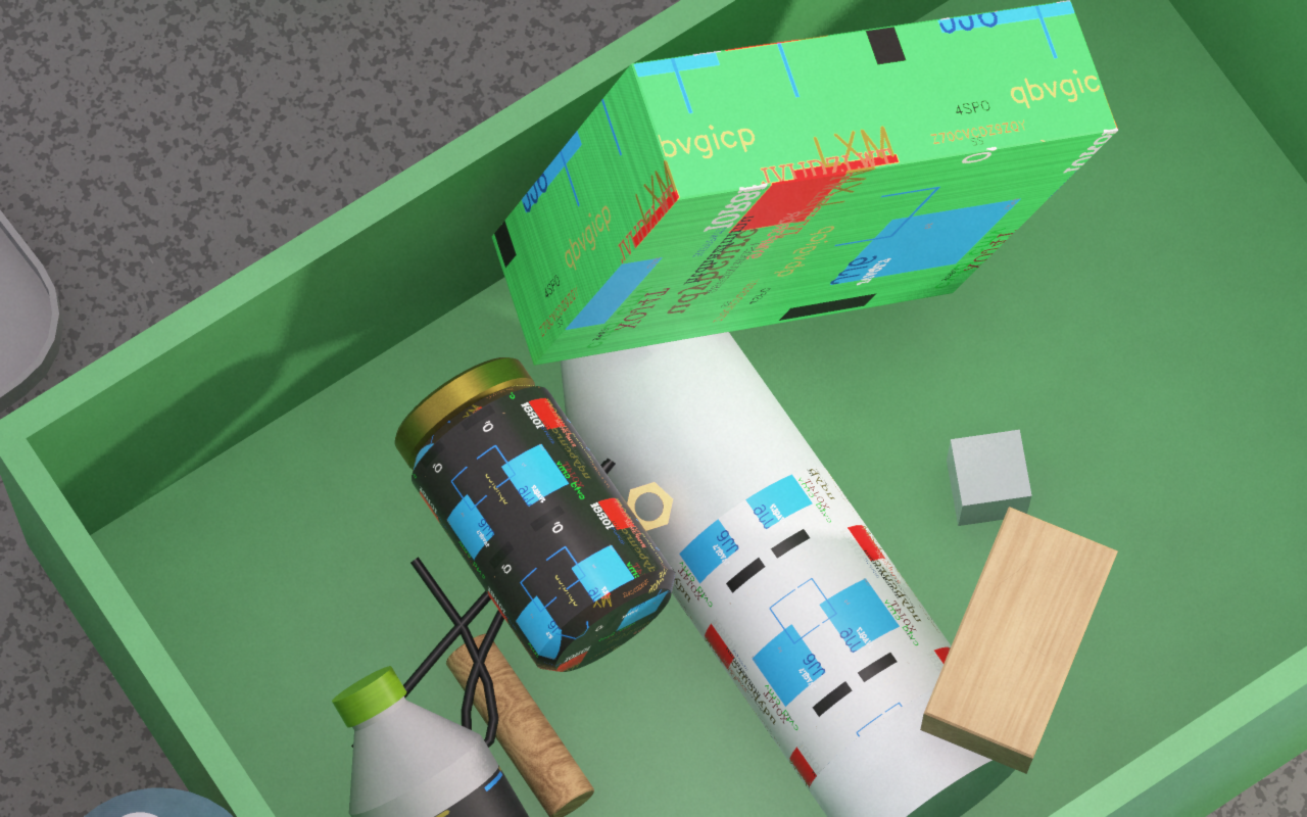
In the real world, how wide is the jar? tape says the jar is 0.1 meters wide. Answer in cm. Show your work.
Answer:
Physical span ~ 10.0 cm (from the question)
There's nothing to calculate: the width is 10.0 cm.
